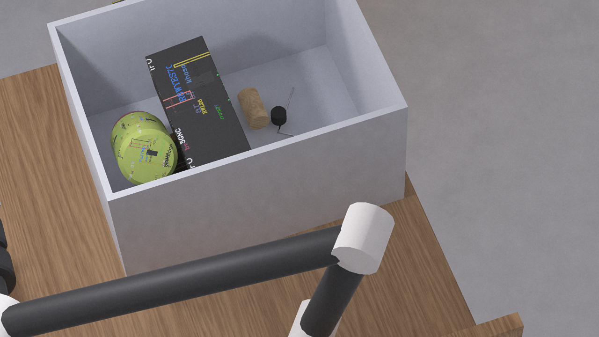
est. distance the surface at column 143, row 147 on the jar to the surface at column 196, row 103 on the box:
0.3 ft
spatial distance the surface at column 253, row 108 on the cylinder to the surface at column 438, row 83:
3.2 ft
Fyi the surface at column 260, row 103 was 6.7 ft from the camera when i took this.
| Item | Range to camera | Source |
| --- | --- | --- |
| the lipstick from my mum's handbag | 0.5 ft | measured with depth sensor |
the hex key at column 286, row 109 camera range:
6.8 ft
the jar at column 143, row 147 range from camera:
6 ft
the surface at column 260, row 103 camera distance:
6.7 ft
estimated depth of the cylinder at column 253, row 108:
6.7 ft
